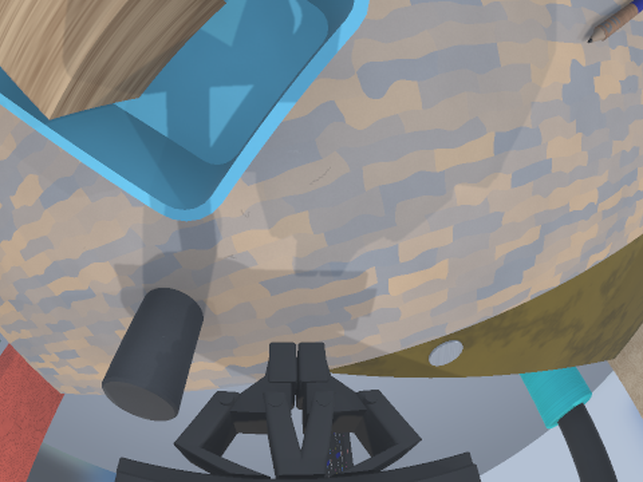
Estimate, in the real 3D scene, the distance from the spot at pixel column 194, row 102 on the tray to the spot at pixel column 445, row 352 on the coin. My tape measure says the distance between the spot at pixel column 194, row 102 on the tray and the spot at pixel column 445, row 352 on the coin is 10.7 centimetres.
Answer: 10.7 centimetres.
